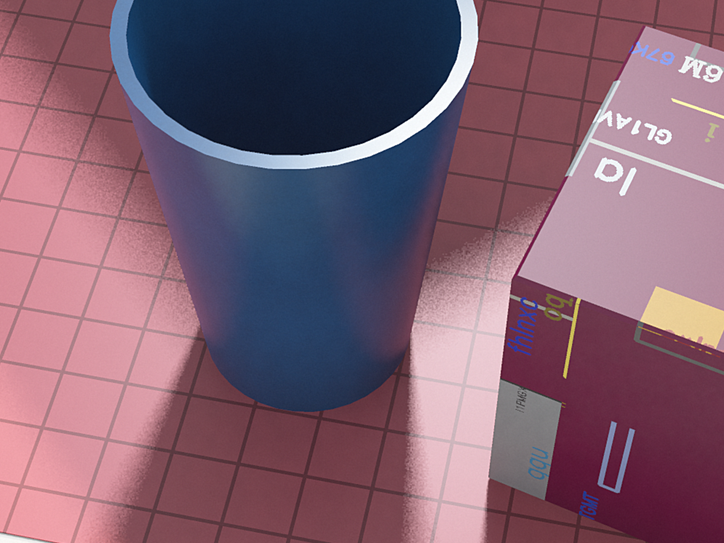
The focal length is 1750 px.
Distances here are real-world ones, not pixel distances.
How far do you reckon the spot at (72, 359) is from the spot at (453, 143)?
11.3 cm
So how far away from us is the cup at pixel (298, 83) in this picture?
37.4 cm
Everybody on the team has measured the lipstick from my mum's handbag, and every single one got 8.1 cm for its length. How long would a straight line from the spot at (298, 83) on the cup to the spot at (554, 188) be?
8.1 cm
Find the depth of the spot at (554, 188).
42.5 cm
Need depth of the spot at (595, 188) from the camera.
32.9 cm
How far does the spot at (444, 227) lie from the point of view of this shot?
41.9 cm
